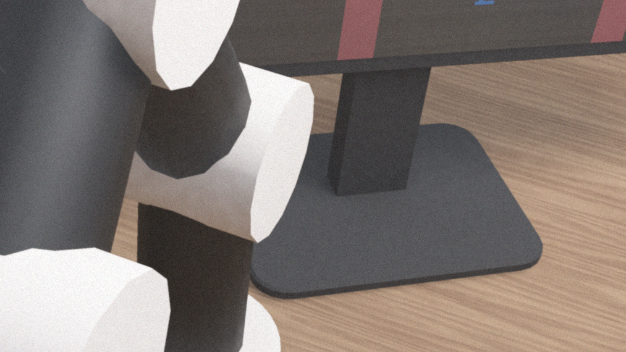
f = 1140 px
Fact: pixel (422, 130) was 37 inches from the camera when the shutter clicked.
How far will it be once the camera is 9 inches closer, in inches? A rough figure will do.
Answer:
28
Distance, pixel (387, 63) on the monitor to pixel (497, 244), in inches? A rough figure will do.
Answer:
6
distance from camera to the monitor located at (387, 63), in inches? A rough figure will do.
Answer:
31
